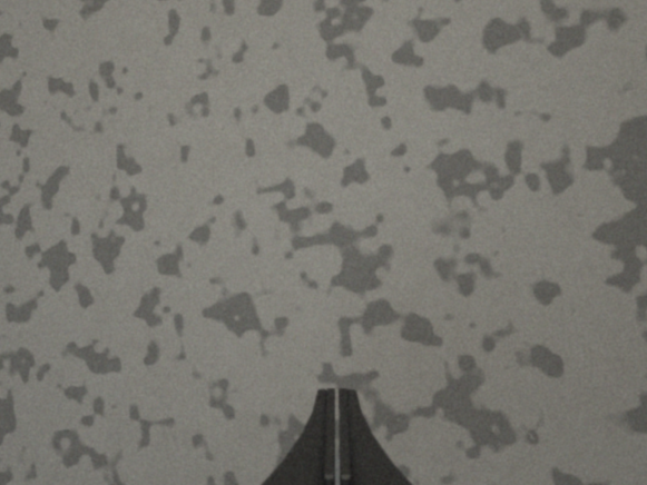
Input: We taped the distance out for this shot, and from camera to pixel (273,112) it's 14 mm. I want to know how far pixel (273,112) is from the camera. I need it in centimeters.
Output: 14 mm can't be right. It looks like about 13.5 centimeters.
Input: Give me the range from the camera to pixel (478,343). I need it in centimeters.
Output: Approx. 11.9 centimeters.
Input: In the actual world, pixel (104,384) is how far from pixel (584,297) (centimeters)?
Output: Approx. 13.8 centimeters.
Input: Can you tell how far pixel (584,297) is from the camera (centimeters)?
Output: Approx. 11.5 centimeters.
